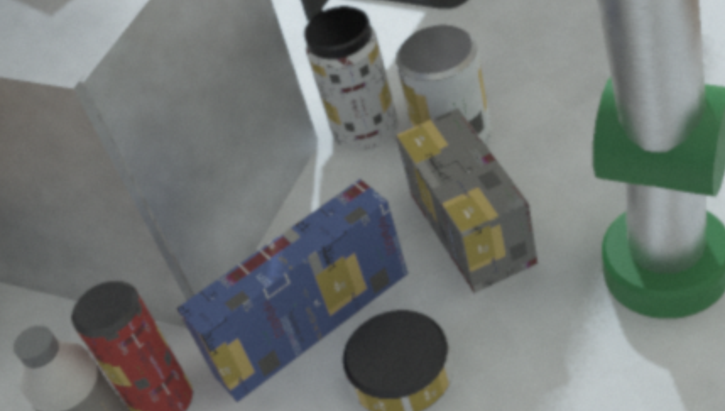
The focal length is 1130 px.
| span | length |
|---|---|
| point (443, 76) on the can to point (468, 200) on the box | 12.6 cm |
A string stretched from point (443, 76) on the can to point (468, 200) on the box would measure 12.6 cm.
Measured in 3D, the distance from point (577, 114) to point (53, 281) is 50.8 cm.
